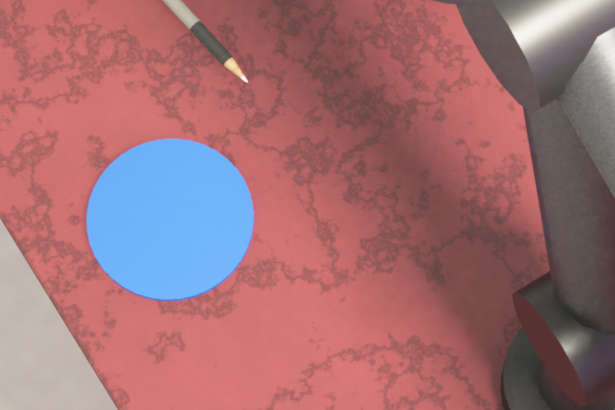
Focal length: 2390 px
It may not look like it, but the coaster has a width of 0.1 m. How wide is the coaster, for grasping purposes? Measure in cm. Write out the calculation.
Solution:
Real size = 10.0 cm, as given
No estimate is needed, so the answer is 10.0 cm.
